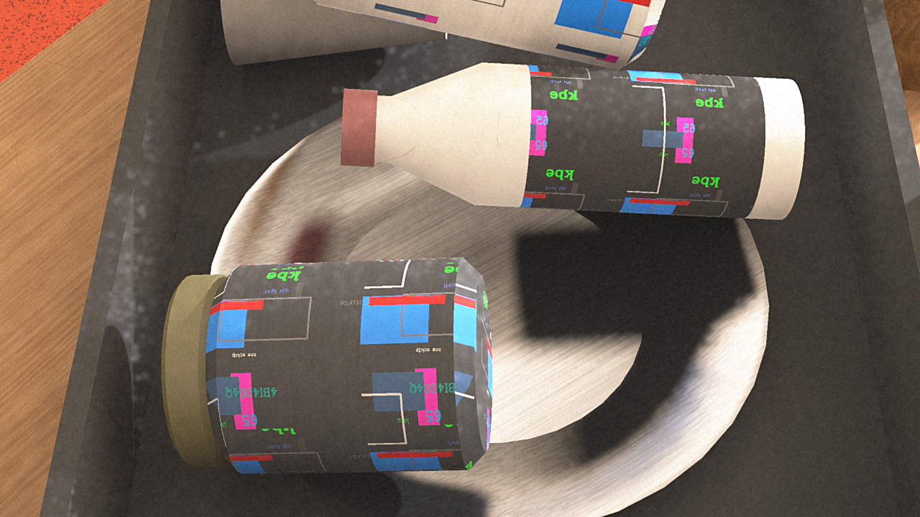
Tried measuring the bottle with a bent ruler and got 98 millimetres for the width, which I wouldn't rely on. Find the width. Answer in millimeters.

55 millimetres.

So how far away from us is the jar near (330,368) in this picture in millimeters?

488 millimetres.

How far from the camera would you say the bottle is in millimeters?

569 millimetres.

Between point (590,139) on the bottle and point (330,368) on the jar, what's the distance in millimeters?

146 millimetres.

